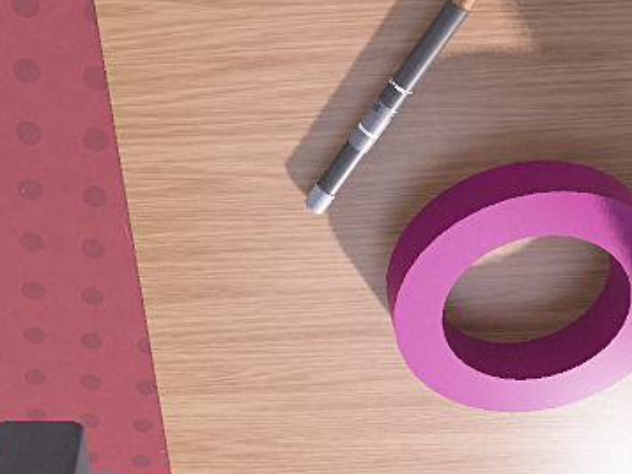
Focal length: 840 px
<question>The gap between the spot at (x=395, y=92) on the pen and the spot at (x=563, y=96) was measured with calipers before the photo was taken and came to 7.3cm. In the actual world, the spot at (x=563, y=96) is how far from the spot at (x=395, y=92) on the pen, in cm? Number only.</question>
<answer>7.3</answer>
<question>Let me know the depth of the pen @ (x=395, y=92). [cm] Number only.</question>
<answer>34.2</answer>
